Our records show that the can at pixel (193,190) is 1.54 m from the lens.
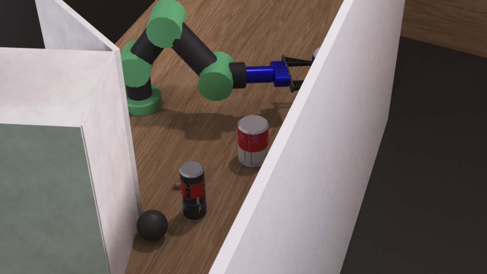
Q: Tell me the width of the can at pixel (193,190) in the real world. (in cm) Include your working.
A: Depth = 154.0 cm (given)
Edge pixels: (181, 191), (205, 189)
Size in pixels = √((205 − 181)² + (191 − 189)²) = 24 px
Focal length ≈ 710 px
Physical size = depth × size in pixels ÷ focal length = 154.0 × 24 ÷ 710 = 5.2 cm
